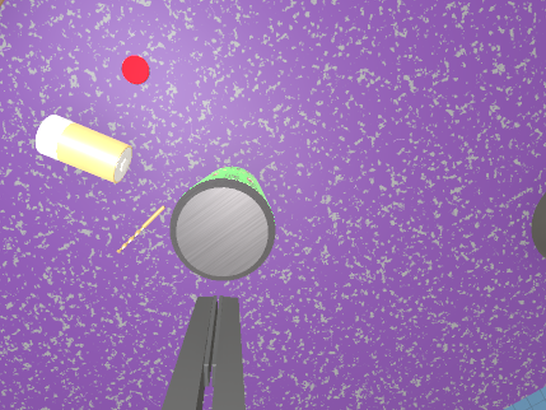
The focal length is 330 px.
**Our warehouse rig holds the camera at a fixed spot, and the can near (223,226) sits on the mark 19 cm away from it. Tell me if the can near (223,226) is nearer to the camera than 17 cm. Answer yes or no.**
no

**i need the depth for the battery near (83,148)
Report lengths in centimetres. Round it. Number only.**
29

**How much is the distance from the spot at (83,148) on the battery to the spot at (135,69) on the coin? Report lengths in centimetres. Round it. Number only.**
9

